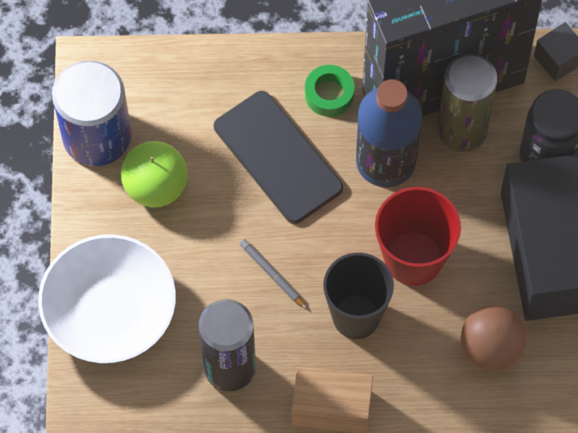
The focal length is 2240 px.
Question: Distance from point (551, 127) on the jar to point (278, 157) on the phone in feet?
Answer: Around 1 ft

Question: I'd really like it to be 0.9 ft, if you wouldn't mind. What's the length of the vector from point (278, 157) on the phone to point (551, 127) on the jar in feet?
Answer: Around 1 ft

